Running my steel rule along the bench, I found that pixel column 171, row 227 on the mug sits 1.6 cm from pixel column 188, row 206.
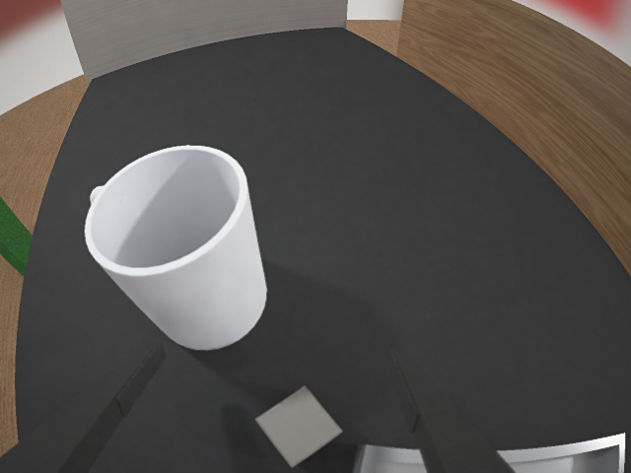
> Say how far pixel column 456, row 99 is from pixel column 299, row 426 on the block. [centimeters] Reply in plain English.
I get 35.5 cm.
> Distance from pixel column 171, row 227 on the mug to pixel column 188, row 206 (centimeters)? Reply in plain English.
1.6 cm, as you mentioned.
